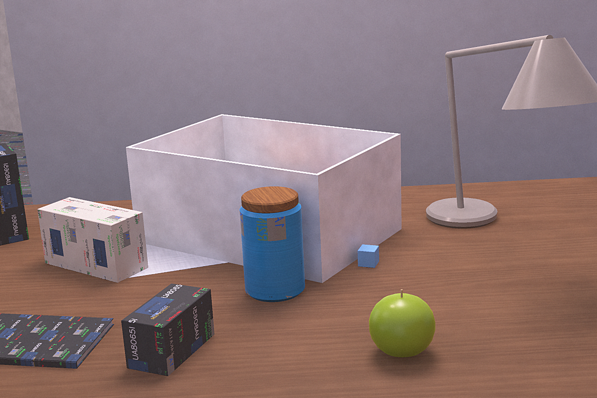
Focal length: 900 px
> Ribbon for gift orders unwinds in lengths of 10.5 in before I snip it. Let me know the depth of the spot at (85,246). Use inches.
55.2
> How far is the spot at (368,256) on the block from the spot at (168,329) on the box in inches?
16.1
